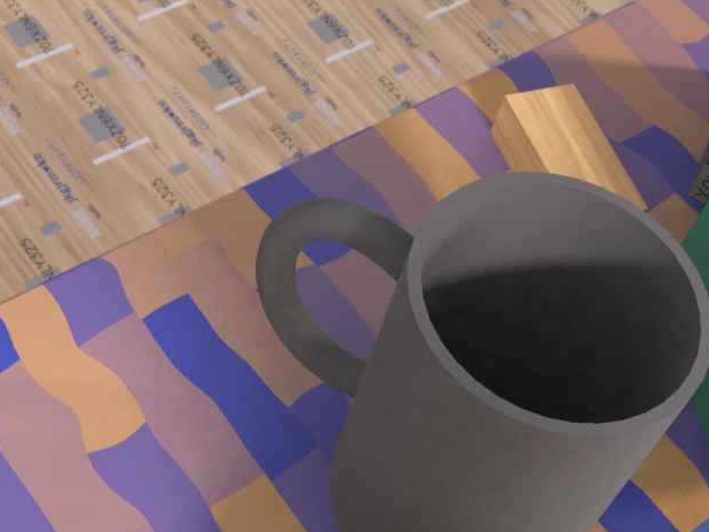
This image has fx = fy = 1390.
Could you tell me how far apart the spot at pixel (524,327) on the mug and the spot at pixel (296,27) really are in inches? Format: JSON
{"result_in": 55.4}
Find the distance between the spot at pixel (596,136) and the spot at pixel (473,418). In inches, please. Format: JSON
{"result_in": 6.9}
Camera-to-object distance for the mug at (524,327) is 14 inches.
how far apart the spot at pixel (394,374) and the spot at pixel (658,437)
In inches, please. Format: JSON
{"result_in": 2.3}
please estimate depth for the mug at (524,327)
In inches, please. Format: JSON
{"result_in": 14}
